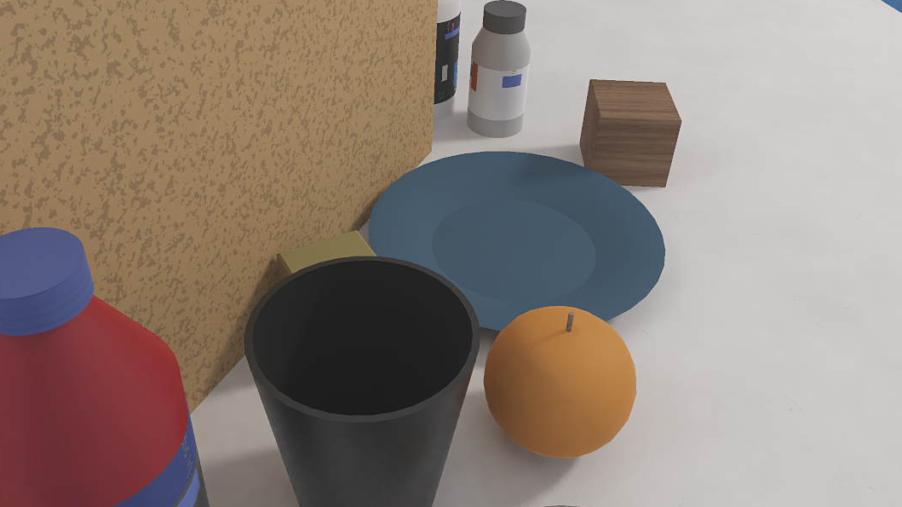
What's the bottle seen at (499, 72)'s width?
4.2 centimeters

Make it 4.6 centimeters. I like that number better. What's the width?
4.2 centimeters

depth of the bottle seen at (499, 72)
58.6 centimeters

